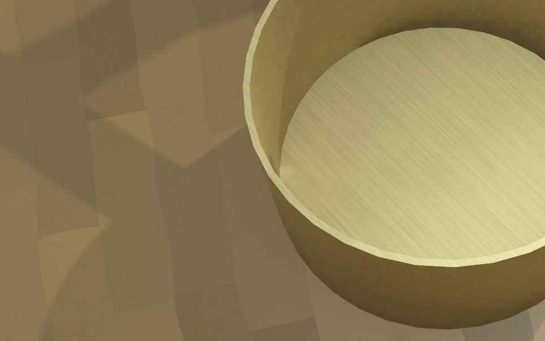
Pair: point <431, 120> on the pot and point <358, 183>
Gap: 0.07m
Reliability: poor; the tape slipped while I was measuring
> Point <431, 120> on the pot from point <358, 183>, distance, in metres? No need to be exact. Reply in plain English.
Point <431, 120> on the pot and point <358, 183> are 0.05m apart.
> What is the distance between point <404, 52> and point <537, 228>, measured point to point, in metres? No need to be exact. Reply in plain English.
The distance from point <404, 52> to point <537, 228> is 0.12m.
